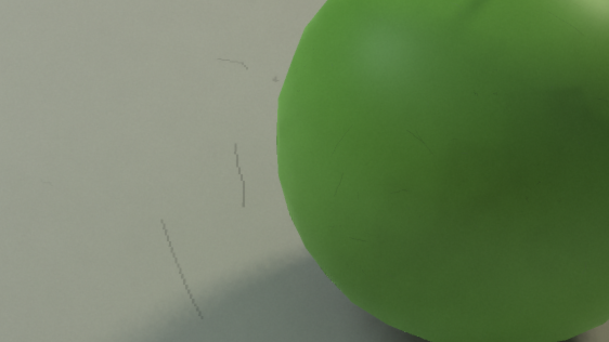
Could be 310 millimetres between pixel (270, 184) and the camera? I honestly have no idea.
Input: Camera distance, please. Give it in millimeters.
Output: 437
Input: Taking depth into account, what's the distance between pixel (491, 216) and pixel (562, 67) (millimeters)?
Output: 27
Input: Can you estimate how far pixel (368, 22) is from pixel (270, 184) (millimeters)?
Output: 76
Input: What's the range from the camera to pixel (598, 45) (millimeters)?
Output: 361
